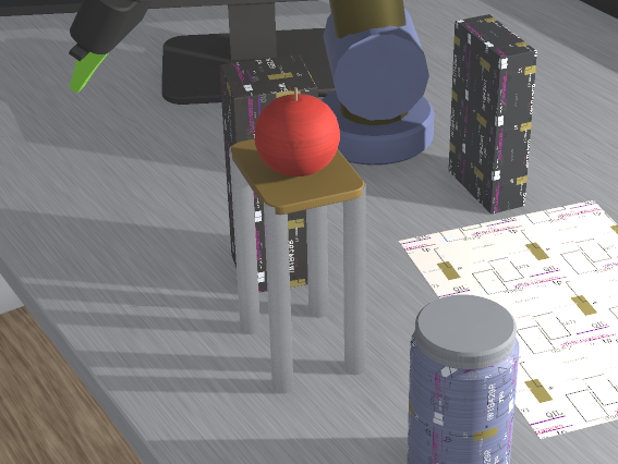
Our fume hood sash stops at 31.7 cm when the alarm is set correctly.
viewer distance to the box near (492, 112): 125 cm
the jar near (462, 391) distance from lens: 91.1 cm
